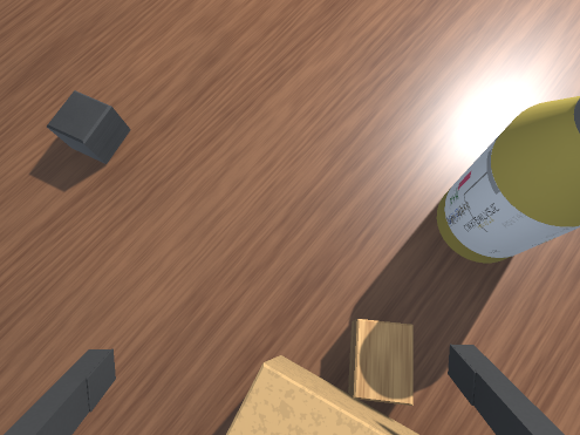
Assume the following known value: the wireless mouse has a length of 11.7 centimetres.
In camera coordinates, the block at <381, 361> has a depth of 18.5 centimetres.
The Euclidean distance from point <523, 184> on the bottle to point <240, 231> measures 15.4 centimetres.
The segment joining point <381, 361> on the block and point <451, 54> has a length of 22.4 centimetres.
